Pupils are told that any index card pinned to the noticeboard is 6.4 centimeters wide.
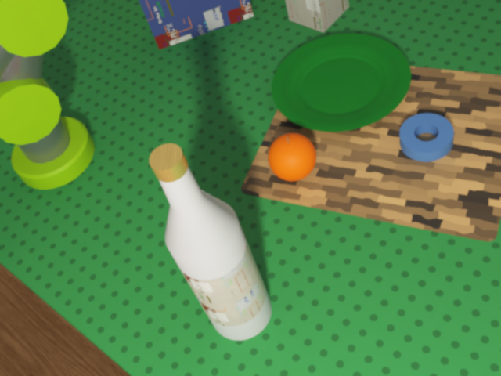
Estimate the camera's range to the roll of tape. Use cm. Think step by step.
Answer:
Physical span ≈ 7.0 cm
Edge pixels: (399, 137), (453, 137)
Span in the image = 453 − 399 = 54 px
Focal length ≈ 630 px
Depth = focal length × physical span / span in the image = 630 × 7.0 / 54 = 81.7 cm
